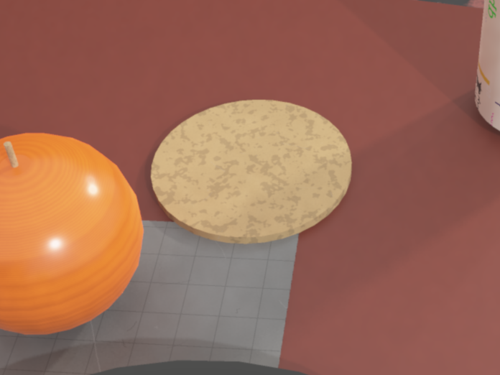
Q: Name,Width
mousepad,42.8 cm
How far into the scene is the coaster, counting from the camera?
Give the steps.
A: True size: about 9.0 cm
Opposite edges: (151, 171), (350, 171)
Size in pixels = 350 - 151 = 199 px
Focal length: about 990 px
Distance from the camera = focal length * true size / size in pixels = 990 * 9.0 / 199 = 44.8 cm
